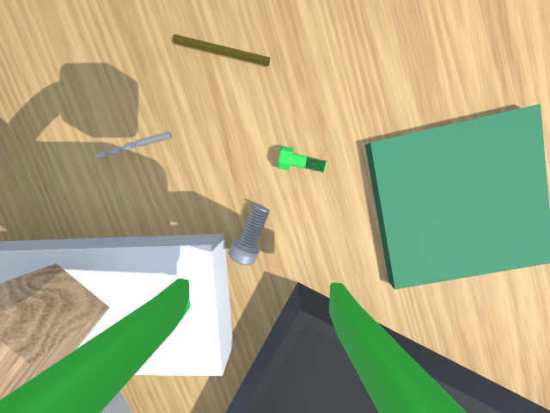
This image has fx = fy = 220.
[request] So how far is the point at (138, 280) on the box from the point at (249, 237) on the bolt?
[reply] 0.07 m.
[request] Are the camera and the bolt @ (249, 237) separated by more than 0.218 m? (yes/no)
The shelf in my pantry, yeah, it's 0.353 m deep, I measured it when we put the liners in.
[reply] No.
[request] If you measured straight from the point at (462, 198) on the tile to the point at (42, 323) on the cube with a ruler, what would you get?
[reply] 0.235 m.
